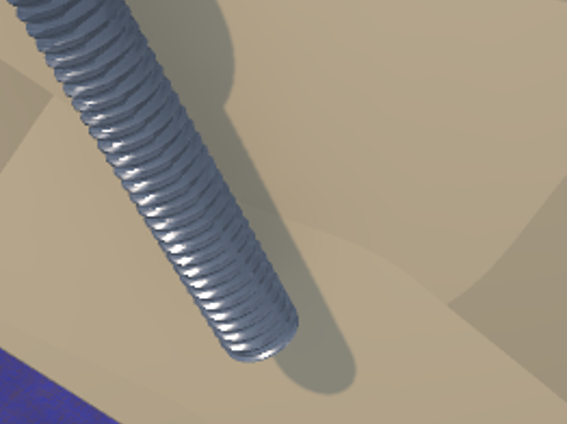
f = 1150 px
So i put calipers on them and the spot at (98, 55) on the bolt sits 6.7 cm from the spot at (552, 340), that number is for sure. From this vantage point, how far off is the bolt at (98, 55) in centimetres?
9.6 cm

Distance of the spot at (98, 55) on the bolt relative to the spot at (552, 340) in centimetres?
6.7 cm

